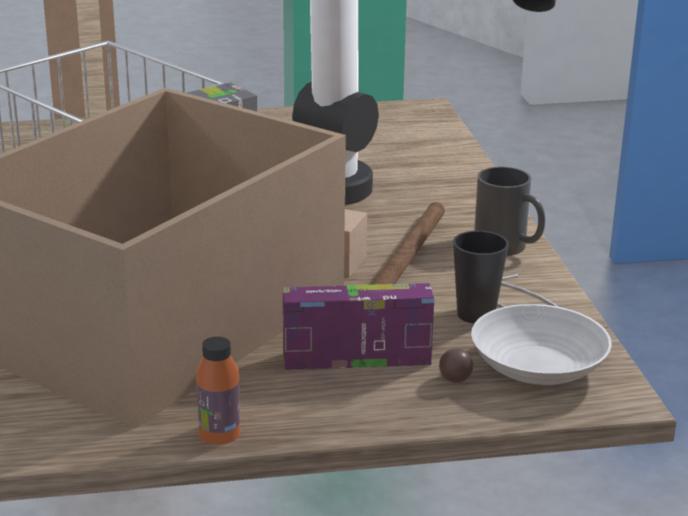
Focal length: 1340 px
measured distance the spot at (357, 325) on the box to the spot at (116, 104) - 7.2 ft.
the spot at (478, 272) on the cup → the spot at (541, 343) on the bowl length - 0.4 ft.
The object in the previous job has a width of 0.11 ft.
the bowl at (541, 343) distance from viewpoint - 5.4 ft.
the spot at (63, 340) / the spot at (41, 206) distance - 0.8 ft.
